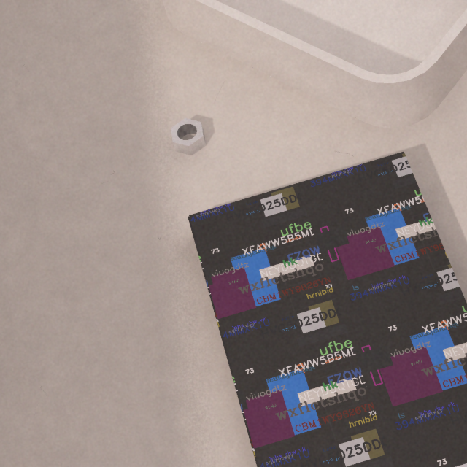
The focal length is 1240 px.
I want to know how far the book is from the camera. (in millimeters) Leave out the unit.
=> 668
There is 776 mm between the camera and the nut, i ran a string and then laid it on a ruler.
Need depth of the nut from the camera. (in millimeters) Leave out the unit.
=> 776
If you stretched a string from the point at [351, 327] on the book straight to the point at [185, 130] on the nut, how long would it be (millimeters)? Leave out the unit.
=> 185
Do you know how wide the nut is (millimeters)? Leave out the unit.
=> 19
